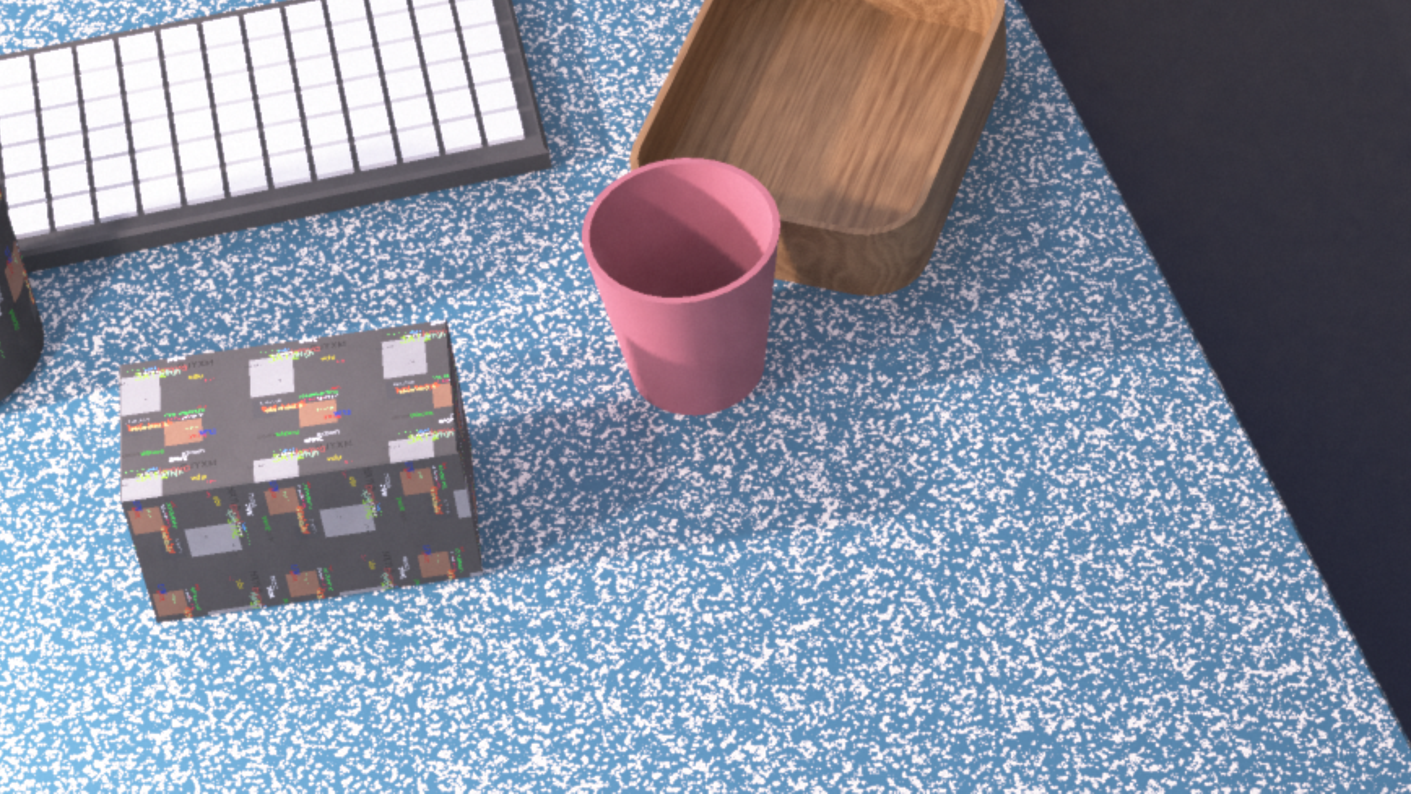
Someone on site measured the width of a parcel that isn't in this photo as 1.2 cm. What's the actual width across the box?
Roughly 14 cm.
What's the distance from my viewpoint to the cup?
Roughly 166 cm.
